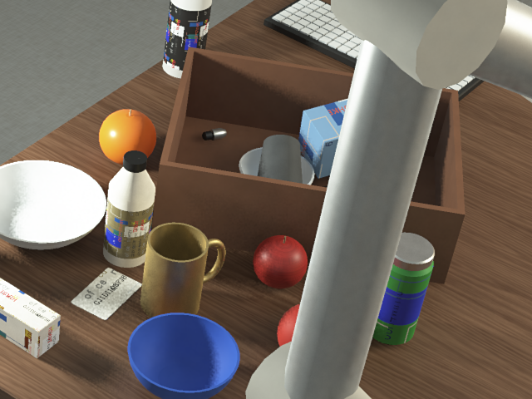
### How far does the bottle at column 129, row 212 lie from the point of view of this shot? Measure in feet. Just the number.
5.6

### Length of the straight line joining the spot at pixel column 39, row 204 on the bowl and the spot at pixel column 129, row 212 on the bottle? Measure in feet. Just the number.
0.6

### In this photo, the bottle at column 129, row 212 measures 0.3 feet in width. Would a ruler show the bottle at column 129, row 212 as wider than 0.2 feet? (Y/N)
Y

